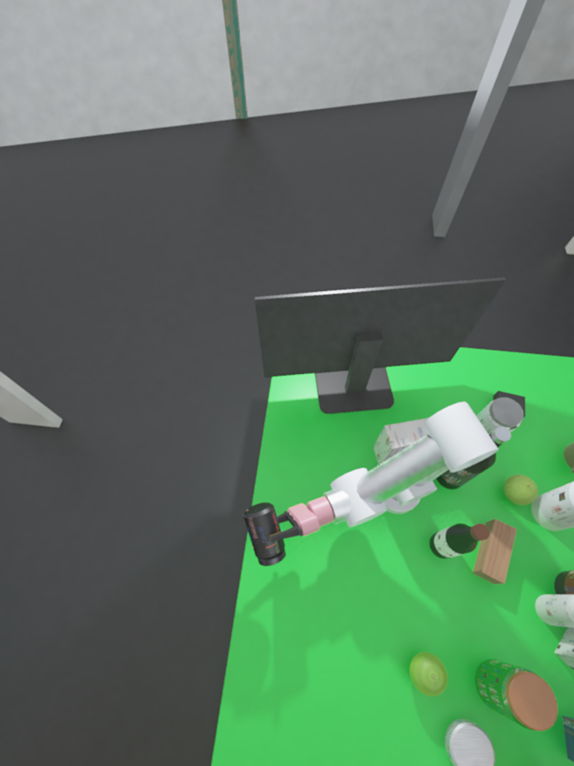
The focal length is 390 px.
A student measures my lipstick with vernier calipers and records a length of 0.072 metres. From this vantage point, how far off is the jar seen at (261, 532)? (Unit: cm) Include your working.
Real size ~ 12.1 cm
Opposite edges: (256, 504), (274, 564)
Size in the image = sqrt((274 - 256)**2 + (564 - 504)**2) = 63 px
Depth = focal length * real size / size in the image = 390 * 12.1 / 63 = 74.9 cm
